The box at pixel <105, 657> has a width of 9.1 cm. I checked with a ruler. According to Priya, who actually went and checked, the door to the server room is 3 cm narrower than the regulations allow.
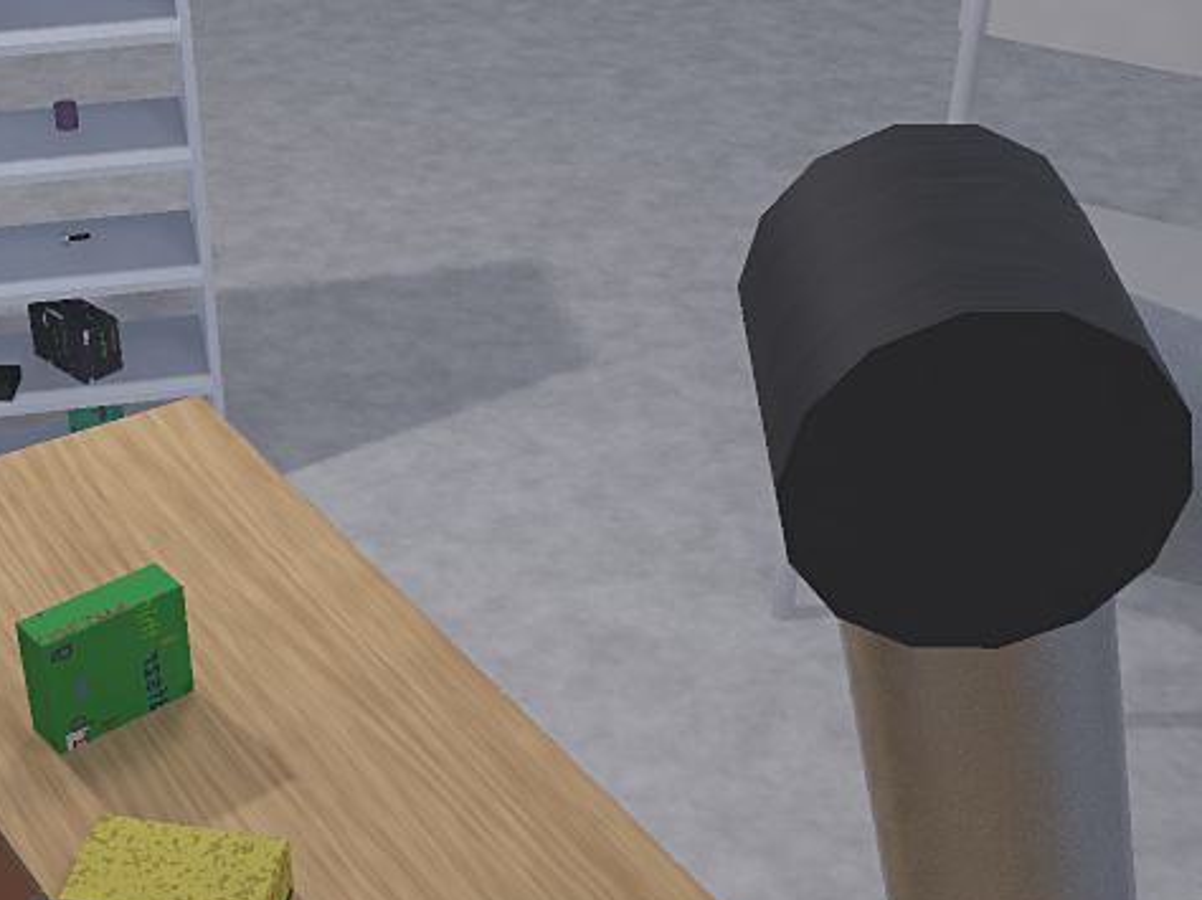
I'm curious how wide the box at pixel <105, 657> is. 9.1 cm
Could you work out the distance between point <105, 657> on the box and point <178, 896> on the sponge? ~16.9 cm
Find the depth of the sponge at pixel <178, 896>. ~89.5 cm
